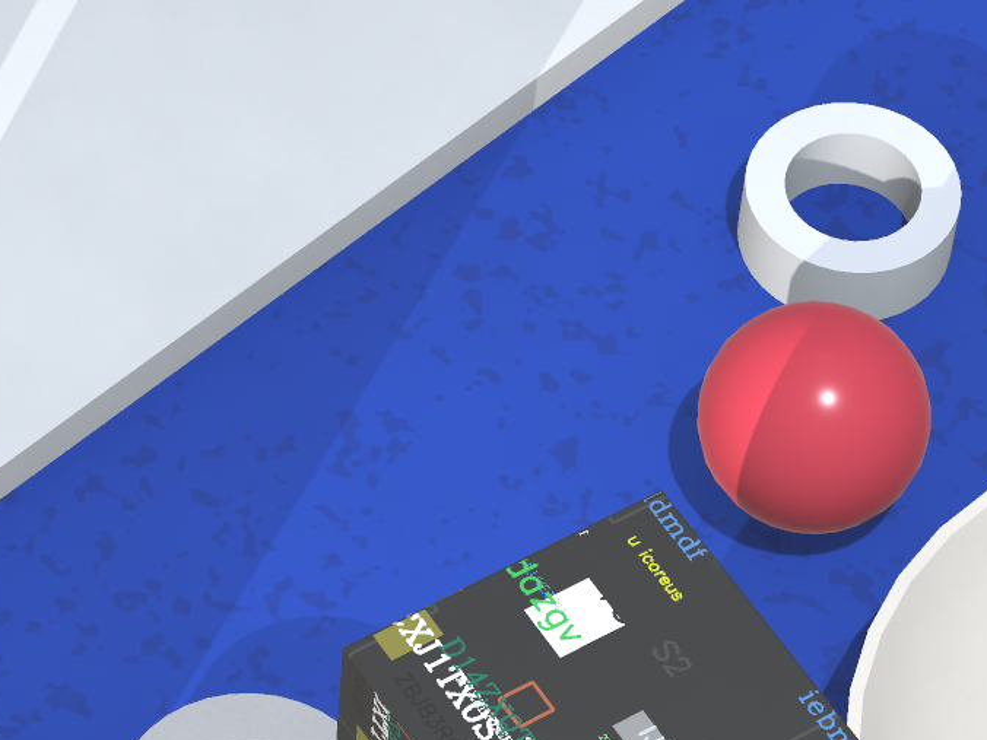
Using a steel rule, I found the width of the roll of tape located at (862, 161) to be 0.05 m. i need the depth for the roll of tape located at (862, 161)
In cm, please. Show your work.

Real size = 5.0 cm, as given
Opposite edges: (744, 190), (956, 225)
Size in pixels = sqrt((956 - 744)**2 + (225 - 190)**2) = 215 px
Focal length ~ 5820 px
Distance from the camera = focal length * real size / size in pixels = 5820 * 5.0 / 215 = 135.3 cm
